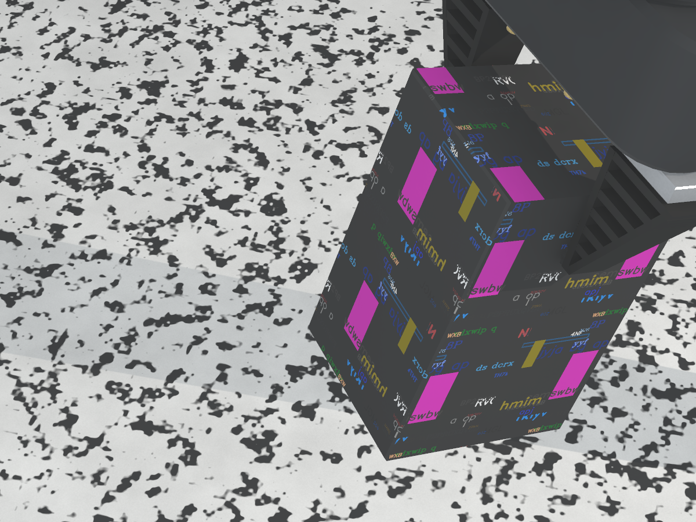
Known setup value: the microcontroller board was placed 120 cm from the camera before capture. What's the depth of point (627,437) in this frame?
94.1 cm

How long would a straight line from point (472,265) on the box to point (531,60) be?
74.2 cm

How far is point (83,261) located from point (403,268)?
55.1 cm

